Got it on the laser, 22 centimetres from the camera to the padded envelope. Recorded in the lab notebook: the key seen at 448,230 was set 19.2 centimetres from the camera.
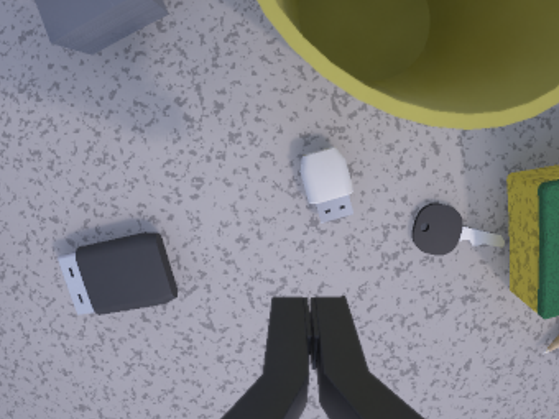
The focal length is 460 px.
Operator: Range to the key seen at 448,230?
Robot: 19.2 centimetres
